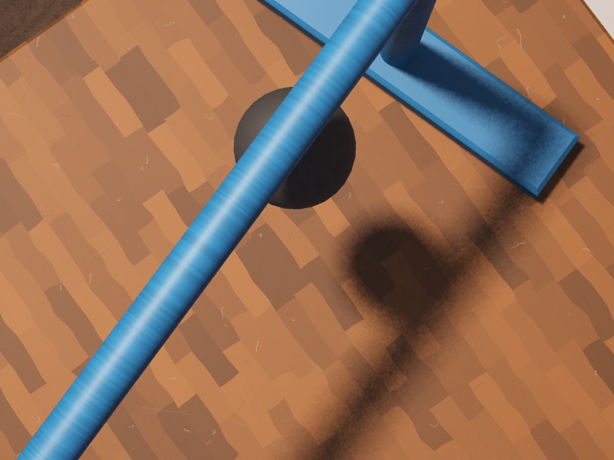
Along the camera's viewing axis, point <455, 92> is 23 inches out.
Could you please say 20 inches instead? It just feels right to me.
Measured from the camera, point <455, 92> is 23 inches away.
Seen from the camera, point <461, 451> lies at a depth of 23 inches.
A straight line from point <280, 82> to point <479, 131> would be 3 inches long.
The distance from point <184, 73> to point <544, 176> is 6 inches.
